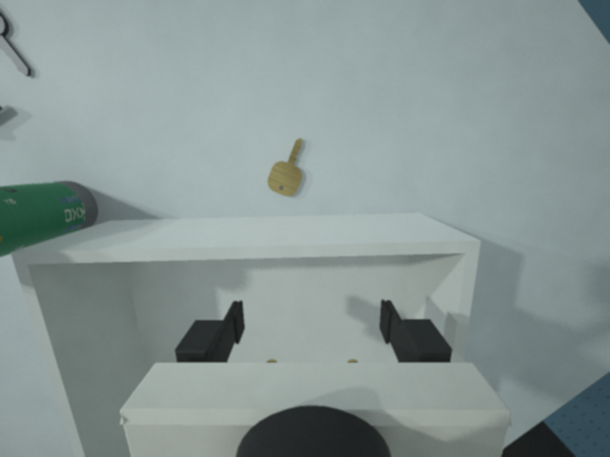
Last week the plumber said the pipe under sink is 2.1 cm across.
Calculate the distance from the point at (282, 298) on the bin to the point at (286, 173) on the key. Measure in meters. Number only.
0.118
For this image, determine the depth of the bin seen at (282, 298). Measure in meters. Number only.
0.258
